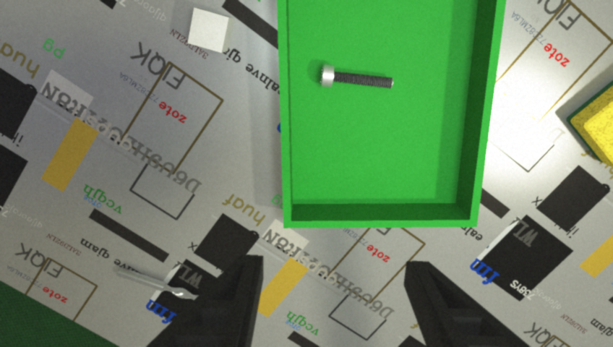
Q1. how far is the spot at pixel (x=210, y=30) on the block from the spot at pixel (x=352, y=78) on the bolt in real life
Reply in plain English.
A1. Straight-line distance, the spot at pixel (x=352, y=78) on the bolt to the spot at pixel (x=210, y=30) on the block: 120 mm.

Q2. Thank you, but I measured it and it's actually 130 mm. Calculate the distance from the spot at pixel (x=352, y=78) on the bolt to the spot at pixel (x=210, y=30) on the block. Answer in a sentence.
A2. The distance from the spot at pixel (x=352, y=78) on the bolt to the spot at pixel (x=210, y=30) on the block is 130 mm.

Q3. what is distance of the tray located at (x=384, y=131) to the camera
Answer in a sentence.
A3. The distance between the lens and the tray located at (x=384, y=131) is 421 mm.

